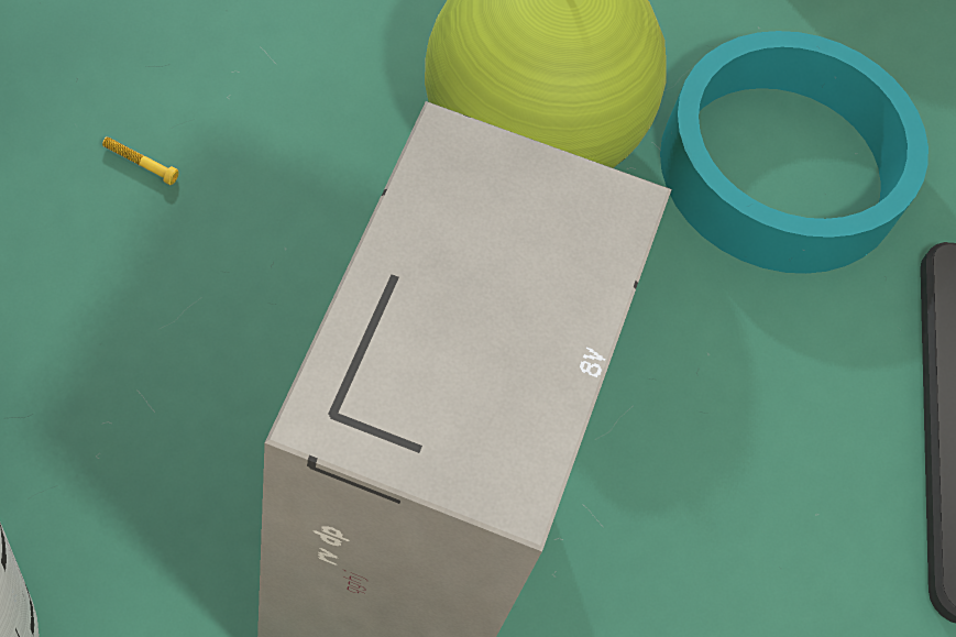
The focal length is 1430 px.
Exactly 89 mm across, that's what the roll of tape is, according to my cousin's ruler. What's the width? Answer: 89 mm
